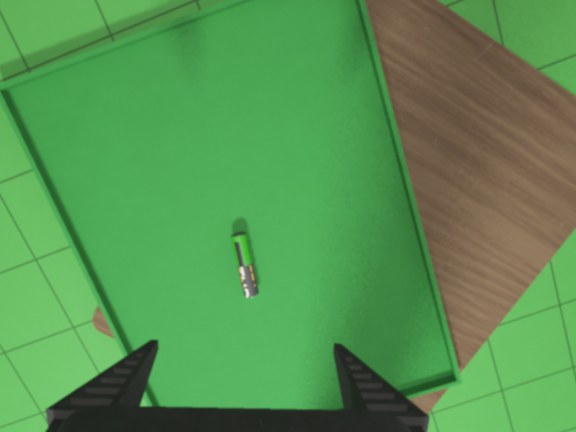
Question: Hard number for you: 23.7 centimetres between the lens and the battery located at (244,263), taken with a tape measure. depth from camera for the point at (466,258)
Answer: 26 centimetres

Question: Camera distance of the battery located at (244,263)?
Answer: 23.7 centimetres

